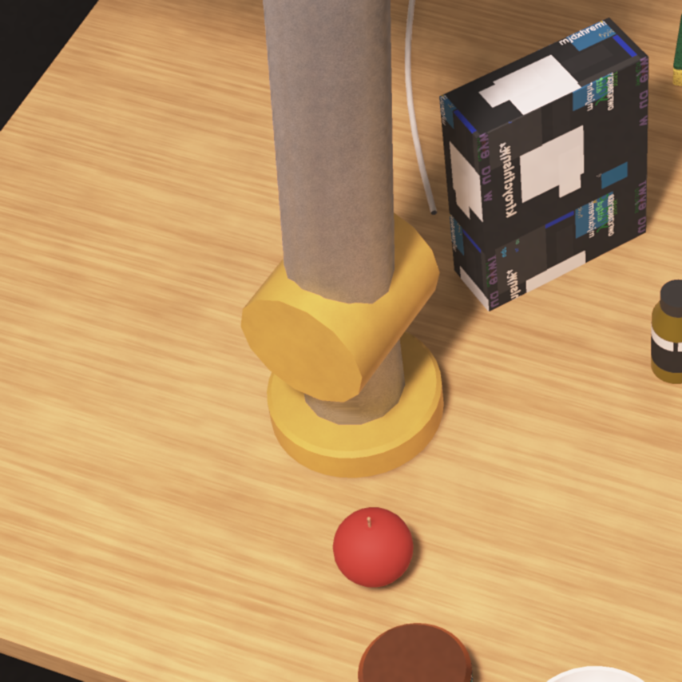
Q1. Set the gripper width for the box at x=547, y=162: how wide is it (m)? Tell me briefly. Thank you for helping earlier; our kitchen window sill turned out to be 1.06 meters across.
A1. Just about 0.18 meters.

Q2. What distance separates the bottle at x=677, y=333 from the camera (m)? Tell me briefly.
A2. 1.77 meters.

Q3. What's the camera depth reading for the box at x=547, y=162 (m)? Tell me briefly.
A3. 1.78 meters or so.

